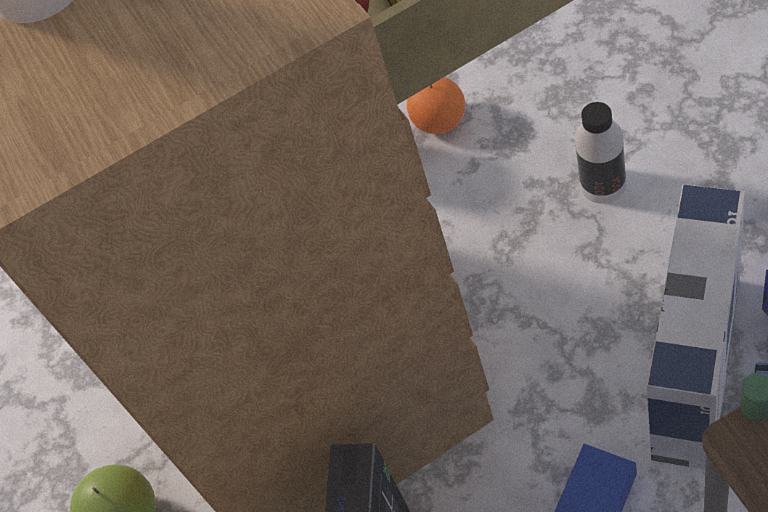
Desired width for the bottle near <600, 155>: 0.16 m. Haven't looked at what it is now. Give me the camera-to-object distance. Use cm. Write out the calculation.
Physical span ≈ 4.8 cm
Edges: (576, 155), (624, 150)
Span in pixels = √((624 − 576)² + (155 − 150)²) = 48 px
Focal length ≈ 1210 px
Distance from the camera = focal length × physical span / span in pixels = 1210 × 4.8 / 48 = 121.0 cm
